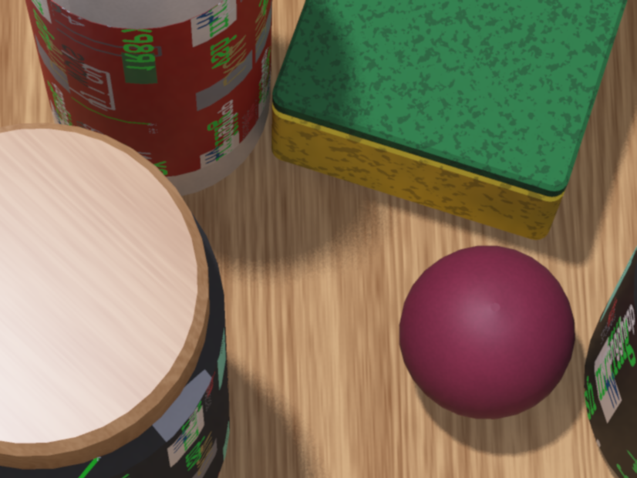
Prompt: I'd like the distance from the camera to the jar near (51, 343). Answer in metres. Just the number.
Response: 0.421

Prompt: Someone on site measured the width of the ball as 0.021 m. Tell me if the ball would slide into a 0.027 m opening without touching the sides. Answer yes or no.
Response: yes

